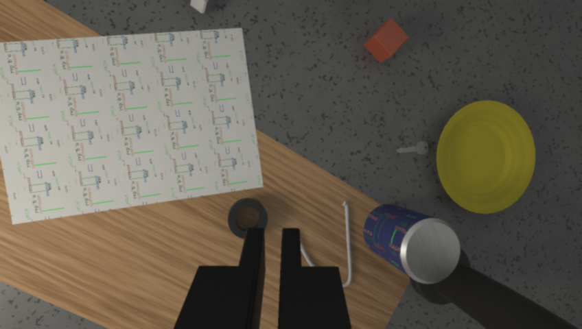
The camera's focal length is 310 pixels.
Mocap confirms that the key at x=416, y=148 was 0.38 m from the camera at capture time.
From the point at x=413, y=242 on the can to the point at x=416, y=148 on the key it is 0.137 m.
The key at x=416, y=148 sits 0.38 m from the camera.
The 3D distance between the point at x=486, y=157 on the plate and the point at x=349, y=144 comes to 0.181 m.
